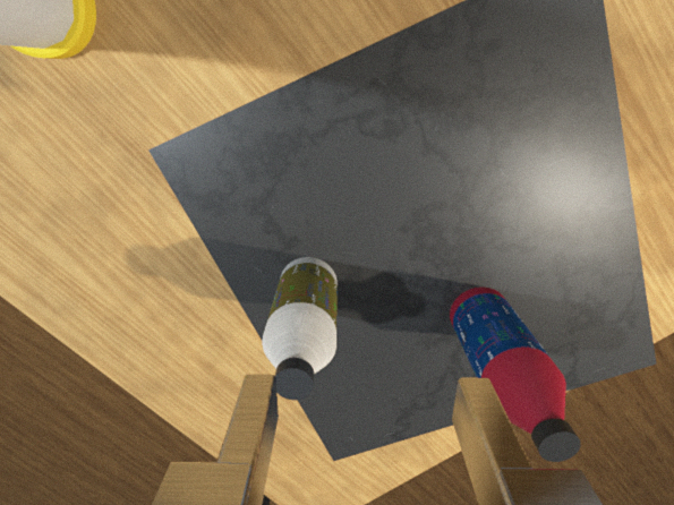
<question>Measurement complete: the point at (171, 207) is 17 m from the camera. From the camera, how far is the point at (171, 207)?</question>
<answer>I think there's been a mix-up: it looks like 16.7 inches, not 17 m.</answer>
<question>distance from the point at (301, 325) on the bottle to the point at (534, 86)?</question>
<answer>My estimate is 11.9 inches.</answer>
